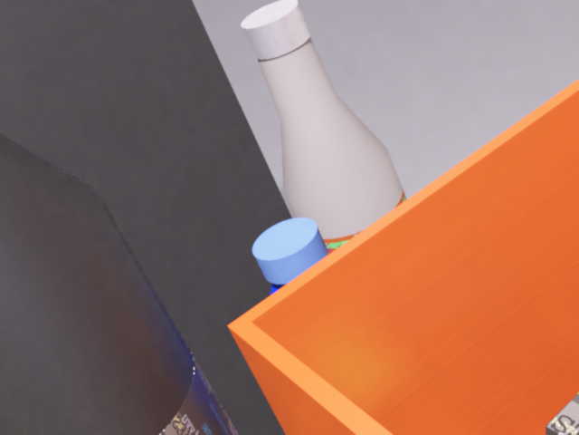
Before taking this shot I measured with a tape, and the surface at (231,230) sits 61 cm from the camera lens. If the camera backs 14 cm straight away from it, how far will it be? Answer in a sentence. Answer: That comes to 75 cm.
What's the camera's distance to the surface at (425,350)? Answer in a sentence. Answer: The scene depth at the surface at (425,350) is 31.5 cm.
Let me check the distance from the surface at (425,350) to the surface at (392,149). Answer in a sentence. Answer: In the real scene, the surface at (425,350) and the surface at (392,149) are separated by 181.3 cm, point to point.
